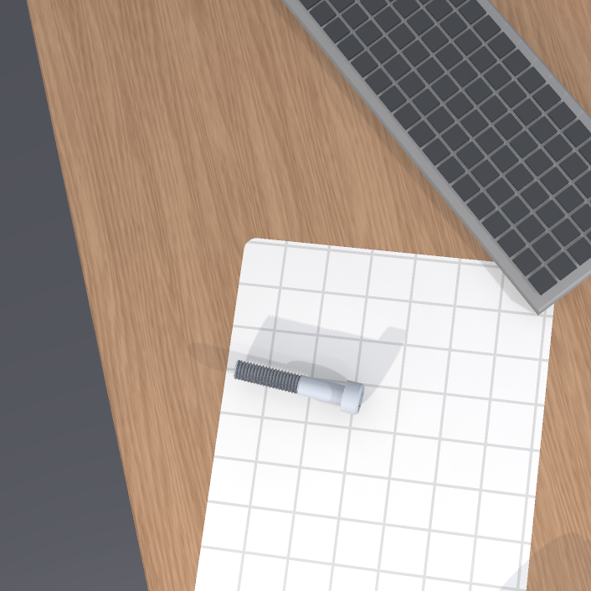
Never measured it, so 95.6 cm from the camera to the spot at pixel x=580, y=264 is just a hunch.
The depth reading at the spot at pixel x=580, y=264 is 104.1 cm.
